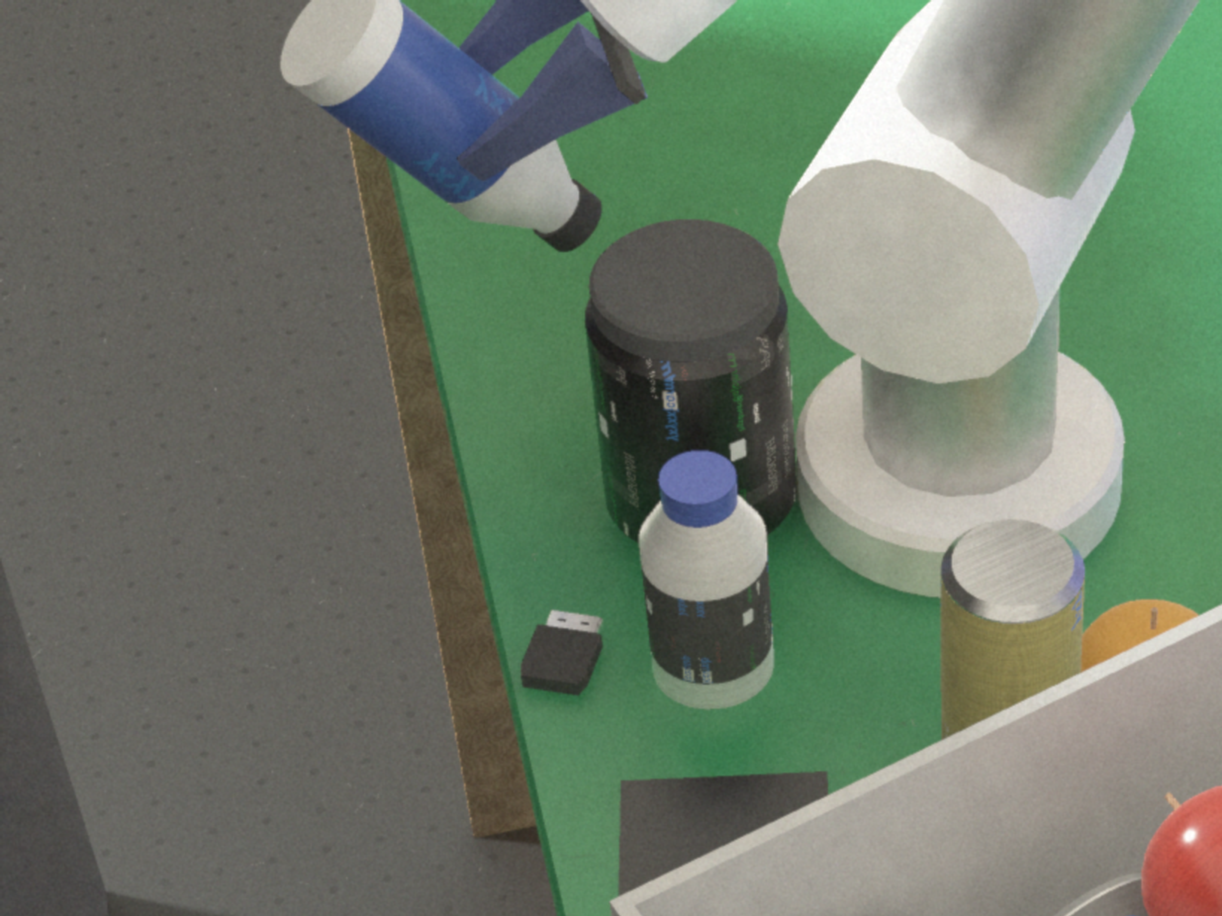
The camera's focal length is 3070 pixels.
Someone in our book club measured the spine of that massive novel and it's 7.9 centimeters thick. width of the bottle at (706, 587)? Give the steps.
Depth ≈ 121.6 cm
Edge pixels: (643, 585), (767, 574)
Apparent size = sqrt((767 - 643)^2 + (585 - 574)^2) = 124 px
True size = depth * apparent size / focal length = 121.6 * 124 / 3070 = 4.9 cm
